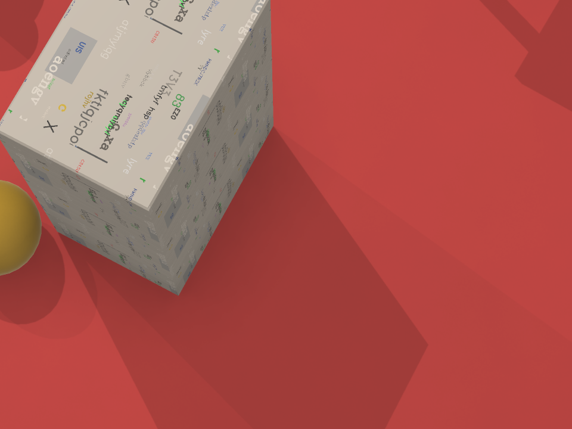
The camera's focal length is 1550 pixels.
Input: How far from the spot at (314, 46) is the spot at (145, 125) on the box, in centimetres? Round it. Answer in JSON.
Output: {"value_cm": 19}
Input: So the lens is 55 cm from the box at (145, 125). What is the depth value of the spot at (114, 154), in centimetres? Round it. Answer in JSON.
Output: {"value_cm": 55}
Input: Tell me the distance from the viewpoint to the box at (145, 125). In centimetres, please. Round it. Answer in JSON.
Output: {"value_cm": 55}
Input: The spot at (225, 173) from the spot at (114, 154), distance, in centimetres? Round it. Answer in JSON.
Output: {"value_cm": 11}
